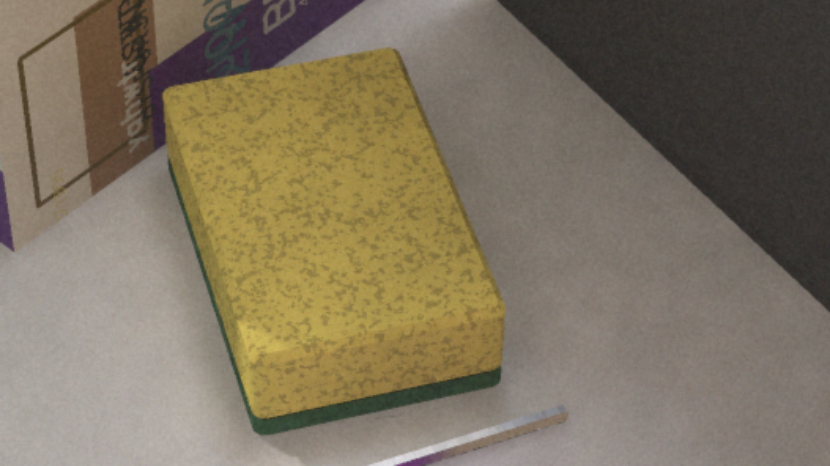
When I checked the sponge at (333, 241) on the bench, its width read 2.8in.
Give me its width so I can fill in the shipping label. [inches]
2.8in.
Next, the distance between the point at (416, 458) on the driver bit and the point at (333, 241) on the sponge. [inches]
~2.4in.
